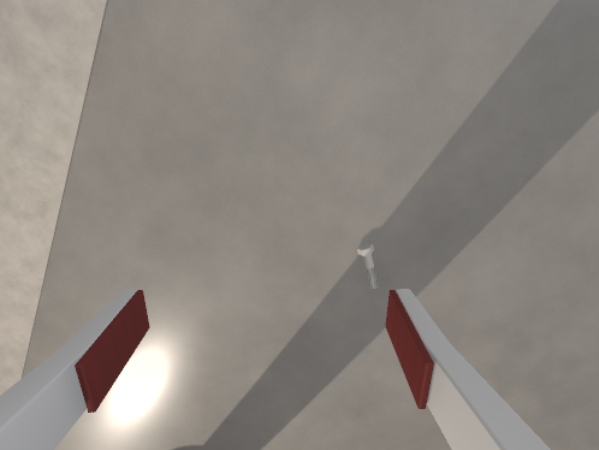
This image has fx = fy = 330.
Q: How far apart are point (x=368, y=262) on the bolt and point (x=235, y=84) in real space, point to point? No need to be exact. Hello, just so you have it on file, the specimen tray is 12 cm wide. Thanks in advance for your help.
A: 14 cm or so.
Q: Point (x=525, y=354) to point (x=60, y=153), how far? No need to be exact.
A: Around 117 cm, point to point.
